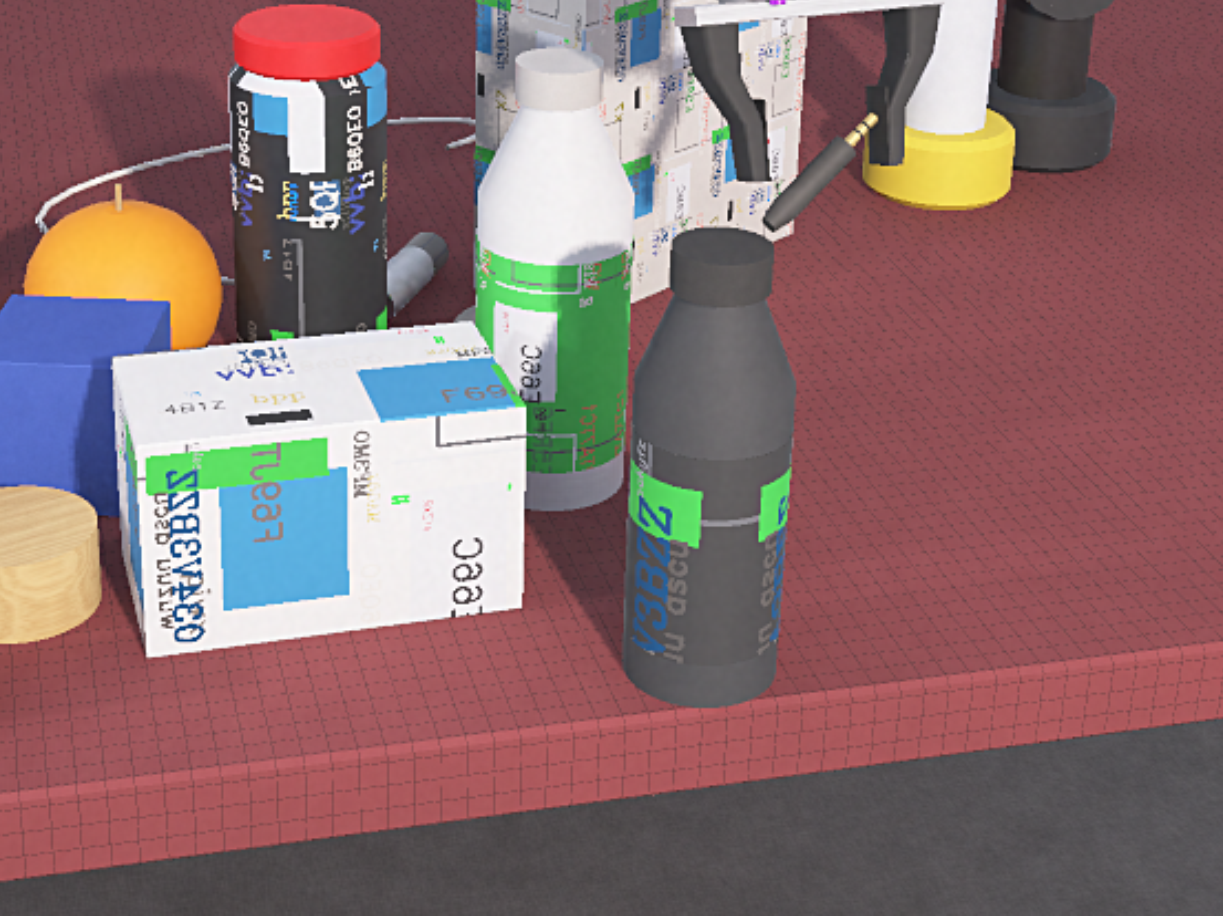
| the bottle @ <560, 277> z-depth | 76 centimeters |
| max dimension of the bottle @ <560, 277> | 16 centimeters |
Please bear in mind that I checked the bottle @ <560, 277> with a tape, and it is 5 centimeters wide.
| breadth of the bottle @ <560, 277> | 5 centimeters |
